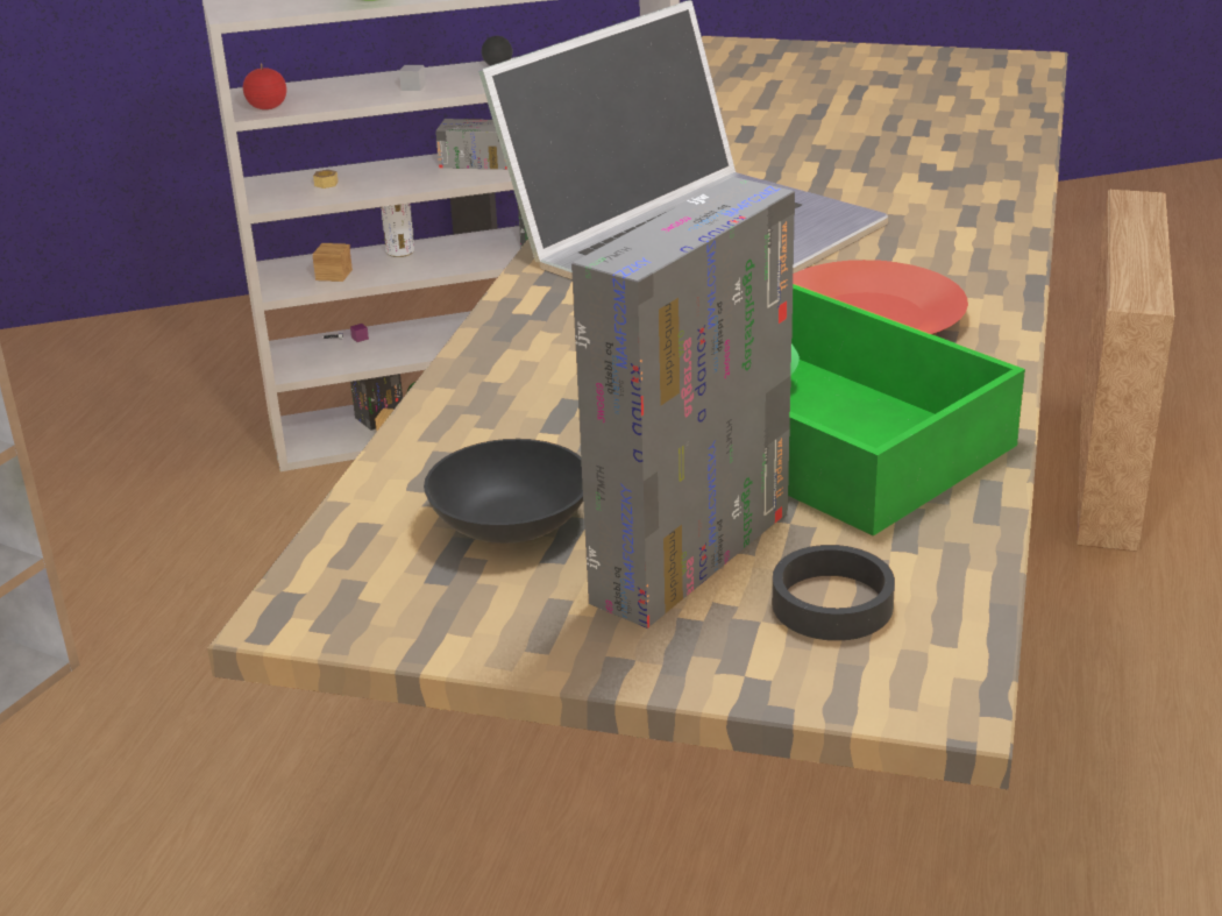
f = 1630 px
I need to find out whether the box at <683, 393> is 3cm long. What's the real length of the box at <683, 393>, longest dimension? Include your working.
Distance from the camera: about 119.7 cm
Opposite edges: (683, 203), (683, 597)
Size in the image = 597 - 203 = 394 px
Real size = distance from the camera * size in the image / focal length = 119.7 * 394 / 1630 = 28.9 cm
